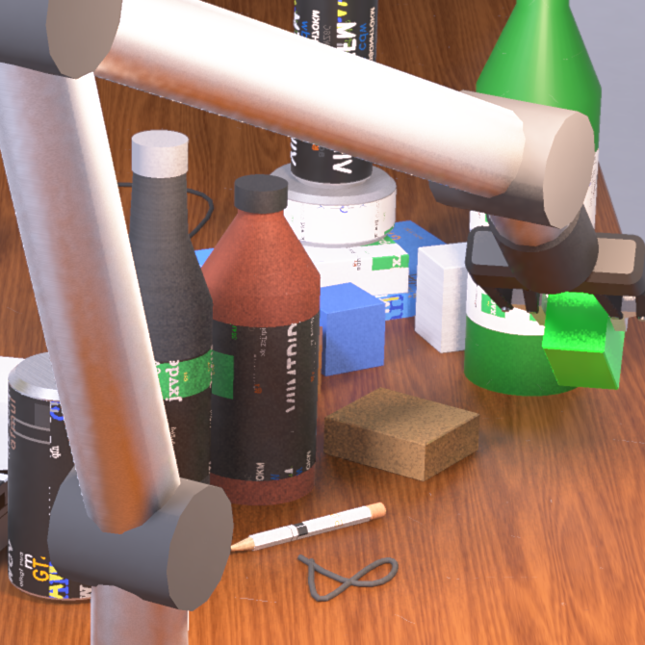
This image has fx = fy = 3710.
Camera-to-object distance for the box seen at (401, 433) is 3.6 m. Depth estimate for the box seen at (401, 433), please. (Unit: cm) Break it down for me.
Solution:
Depth = 360.0 cm, as given
No estimate is needed, so the answer is 360.0 cm.
